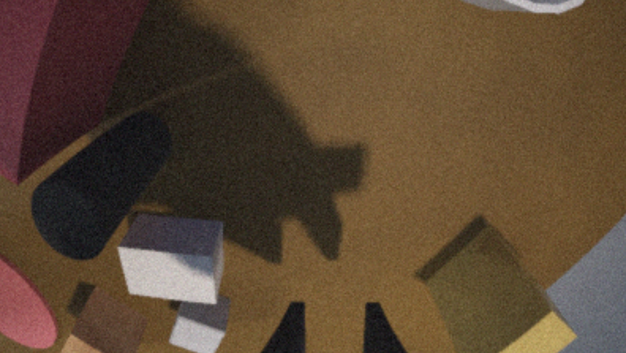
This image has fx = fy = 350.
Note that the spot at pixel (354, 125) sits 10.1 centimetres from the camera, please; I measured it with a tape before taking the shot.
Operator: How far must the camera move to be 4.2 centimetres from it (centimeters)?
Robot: 5.9
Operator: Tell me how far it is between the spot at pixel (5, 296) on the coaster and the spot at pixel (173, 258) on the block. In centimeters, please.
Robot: 12.4
